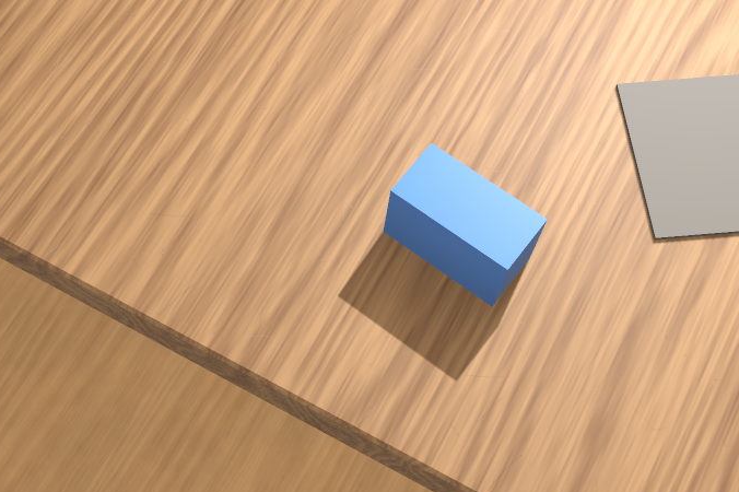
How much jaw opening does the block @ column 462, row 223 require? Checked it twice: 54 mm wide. 54 mm.
